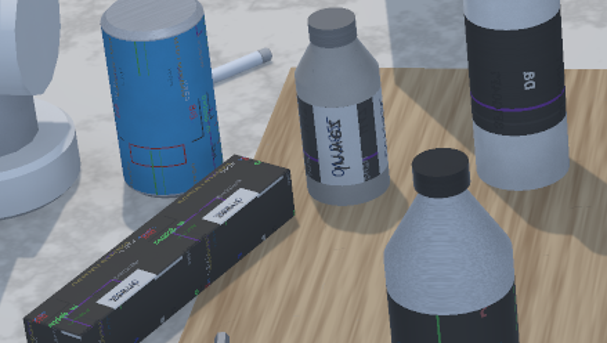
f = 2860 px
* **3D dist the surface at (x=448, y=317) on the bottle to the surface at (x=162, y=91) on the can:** 0.4 m.
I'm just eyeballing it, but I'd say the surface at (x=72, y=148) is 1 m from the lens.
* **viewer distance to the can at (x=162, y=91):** 1.8 m.
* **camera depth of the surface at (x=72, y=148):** 1.9 m.
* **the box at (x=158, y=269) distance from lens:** 1.7 m.
